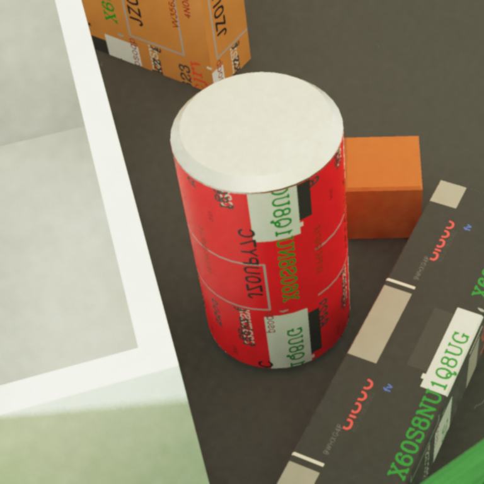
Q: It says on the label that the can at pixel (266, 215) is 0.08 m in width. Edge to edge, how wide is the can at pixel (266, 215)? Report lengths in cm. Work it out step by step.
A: Physical size = 8.0 cm (your figure)
There's nothing to calculate: the width is 8.0 cm.
